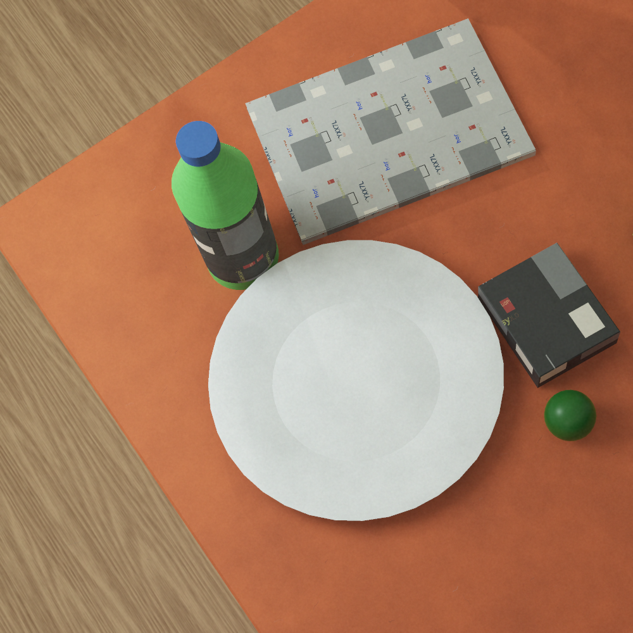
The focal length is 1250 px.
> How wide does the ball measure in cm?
About 3.9 centimetres.
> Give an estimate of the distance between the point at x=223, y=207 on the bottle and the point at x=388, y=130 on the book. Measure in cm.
Estimated: 22.7 centimetres.
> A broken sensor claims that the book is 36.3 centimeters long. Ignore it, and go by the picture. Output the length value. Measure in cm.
About 21.4 centimetres, I think.
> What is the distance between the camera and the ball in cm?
94.6 centimetres.
